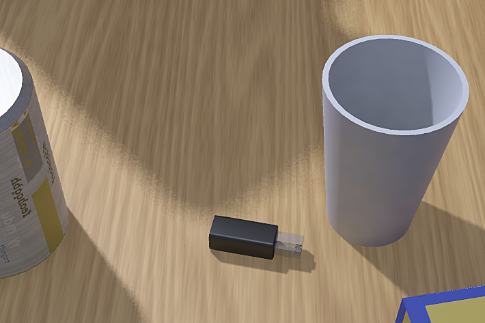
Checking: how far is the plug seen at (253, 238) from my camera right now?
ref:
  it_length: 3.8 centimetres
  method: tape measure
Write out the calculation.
Physical size = 3.8 cm (as stated)
Endpoints: (209, 231), (302, 247)
Size in the image = √((302 - 209)² + (247 - 231)²) = 94 px
Focal length ≈ 800 px
Depth = focal length · physical size / size in the image = 800 · 3.8 / 94 = 32.3 cm
